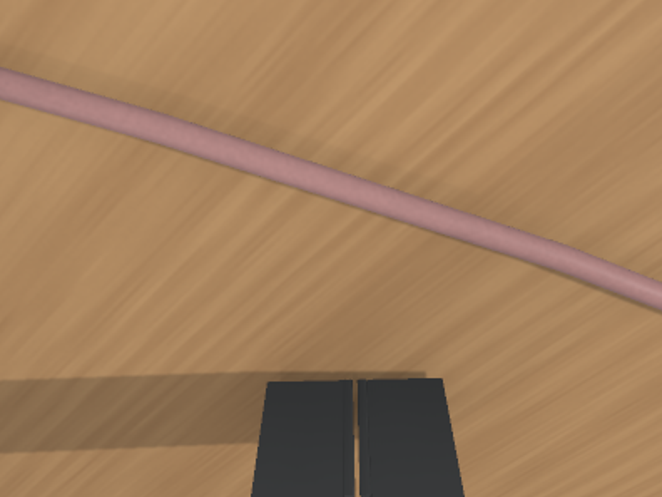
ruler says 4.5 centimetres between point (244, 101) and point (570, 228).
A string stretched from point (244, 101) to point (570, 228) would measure 4.5 centimetres.
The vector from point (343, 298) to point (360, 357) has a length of 1.1 centimetres.
